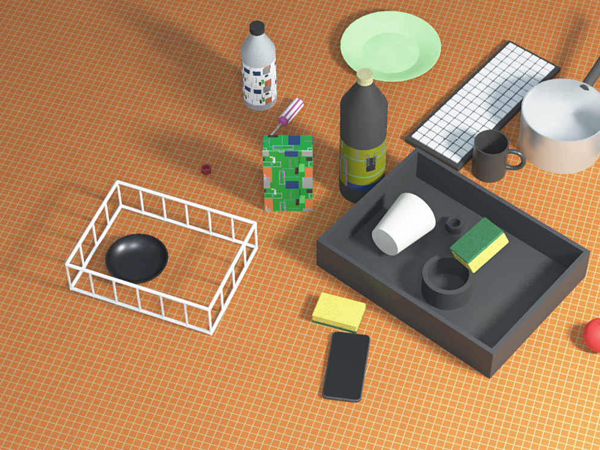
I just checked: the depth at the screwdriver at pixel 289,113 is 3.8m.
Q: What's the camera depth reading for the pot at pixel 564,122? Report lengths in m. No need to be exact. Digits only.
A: 3.8
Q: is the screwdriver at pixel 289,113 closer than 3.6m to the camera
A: No
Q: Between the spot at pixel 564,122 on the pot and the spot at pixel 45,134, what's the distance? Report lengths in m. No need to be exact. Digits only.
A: 1.2
